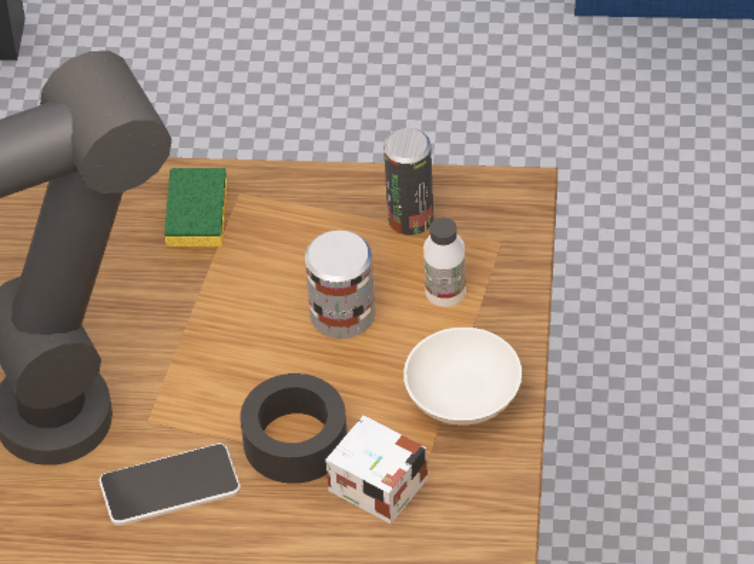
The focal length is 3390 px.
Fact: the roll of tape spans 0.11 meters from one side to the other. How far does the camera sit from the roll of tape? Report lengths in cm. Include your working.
Physical size ≈ 11.0 cm (as stated)
Edges: (243, 432), (345, 424)
Size in pixels = sqrt((345 - 243)^2 + (432 - 424)^2) = 102 px
Depth = focal length * physical size / size in pixels = 3390 * 11.0 / 102 = 365.6 cm
